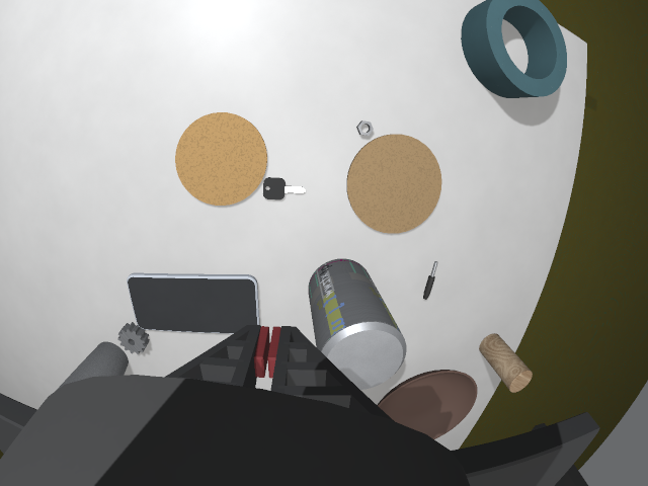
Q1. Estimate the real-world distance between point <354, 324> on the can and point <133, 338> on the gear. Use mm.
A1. about 266mm

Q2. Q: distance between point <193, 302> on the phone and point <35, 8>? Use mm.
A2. about 398mm

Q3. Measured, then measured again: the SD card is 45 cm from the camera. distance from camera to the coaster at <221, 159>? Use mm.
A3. about 273mm

